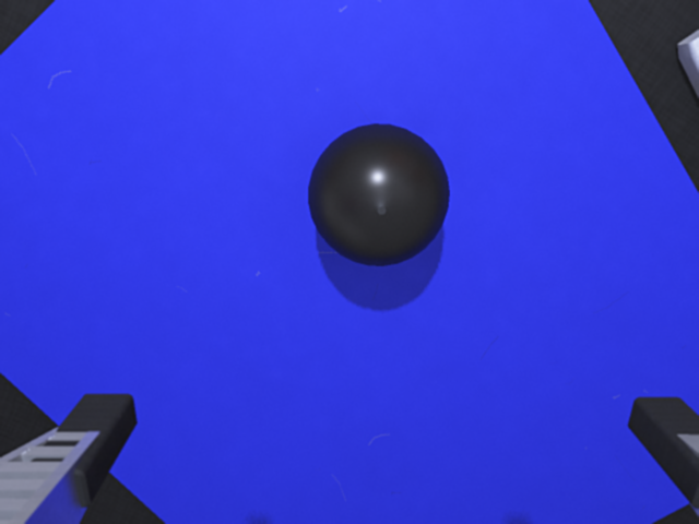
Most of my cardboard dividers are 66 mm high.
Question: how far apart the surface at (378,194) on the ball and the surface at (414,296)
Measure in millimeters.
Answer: 94 mm

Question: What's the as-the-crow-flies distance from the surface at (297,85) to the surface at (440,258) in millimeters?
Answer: 114 mm

